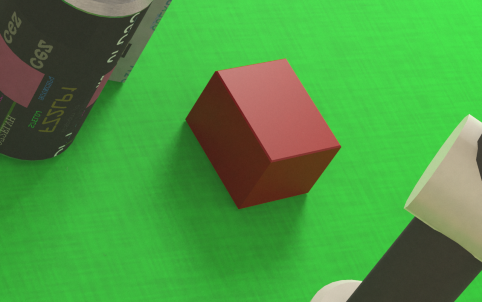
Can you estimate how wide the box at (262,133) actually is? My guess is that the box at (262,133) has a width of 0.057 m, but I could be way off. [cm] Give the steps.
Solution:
Distance: about 104.5 cm
Opposite edges: (210, 162), (312, 101)
Span in pixels = sqrt((312 - 210)^2 + (162 - 101)^2) = 119 px
Focal length: about 1950 px
Physical span = distance * span in pixels / focal length = 104.5 * 119 / 1950 = 6.4 cm
